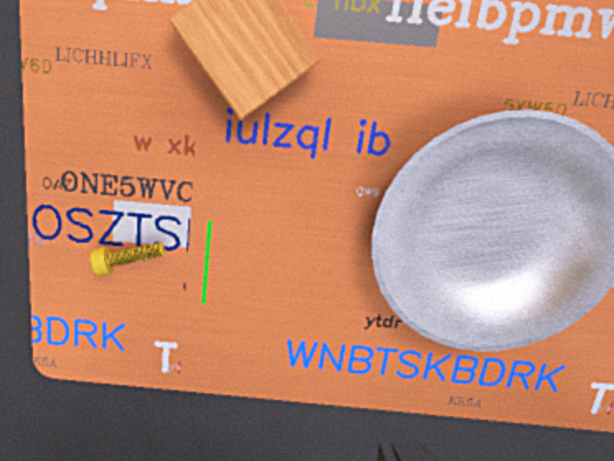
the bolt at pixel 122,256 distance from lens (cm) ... 33.3
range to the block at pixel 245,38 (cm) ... 28.6
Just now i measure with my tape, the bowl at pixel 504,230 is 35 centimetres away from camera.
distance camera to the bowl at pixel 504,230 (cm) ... 35
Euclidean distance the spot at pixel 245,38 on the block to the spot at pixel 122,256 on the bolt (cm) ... 12.7
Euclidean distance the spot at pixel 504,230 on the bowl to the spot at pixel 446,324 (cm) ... 5.6
